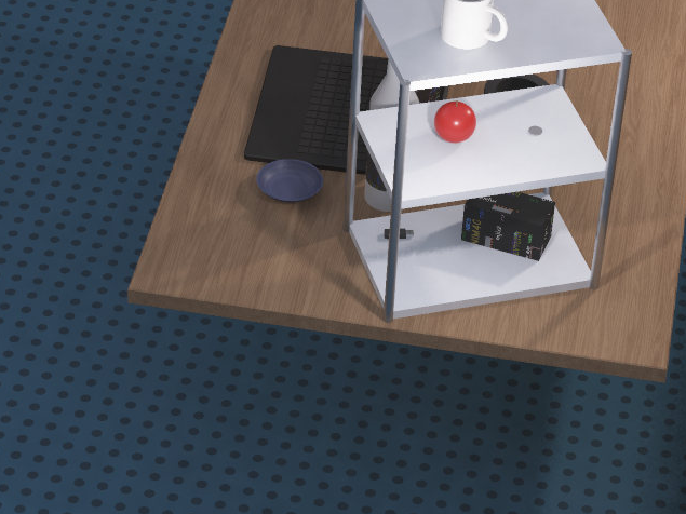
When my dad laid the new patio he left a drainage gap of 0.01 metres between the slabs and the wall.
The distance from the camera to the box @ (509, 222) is 3.95 metres.
